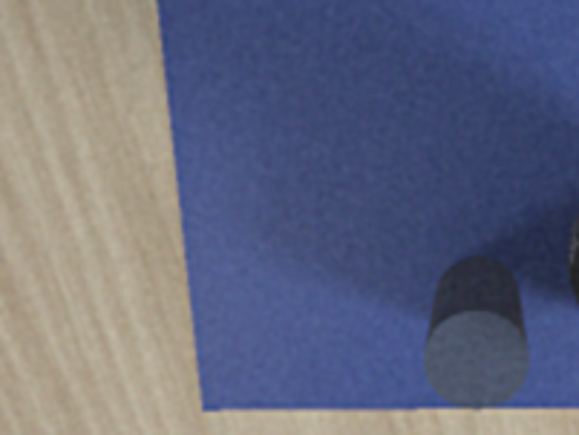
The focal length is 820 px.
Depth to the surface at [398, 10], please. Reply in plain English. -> About 305 millimeters.
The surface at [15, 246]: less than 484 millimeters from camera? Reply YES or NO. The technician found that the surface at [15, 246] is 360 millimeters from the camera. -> YES
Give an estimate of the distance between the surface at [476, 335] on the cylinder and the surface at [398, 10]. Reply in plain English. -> It comes to 126 millimeters.
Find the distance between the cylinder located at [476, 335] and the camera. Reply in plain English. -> Depth: 252 millimeters.
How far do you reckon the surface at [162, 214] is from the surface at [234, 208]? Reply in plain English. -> It comes to 29 millimeters.
